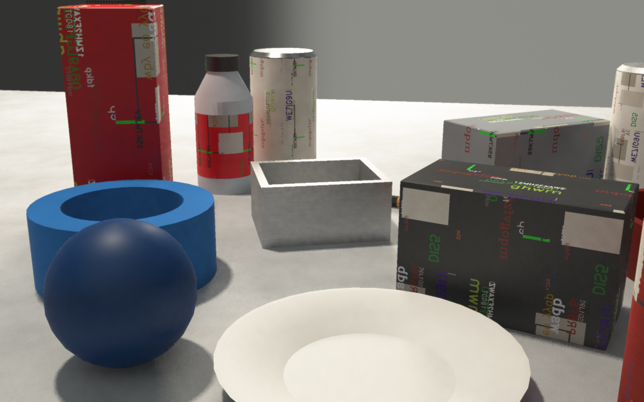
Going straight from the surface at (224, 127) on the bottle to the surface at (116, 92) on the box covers 0.133 meters.
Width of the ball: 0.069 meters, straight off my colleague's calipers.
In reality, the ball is 0.069 meters wide.
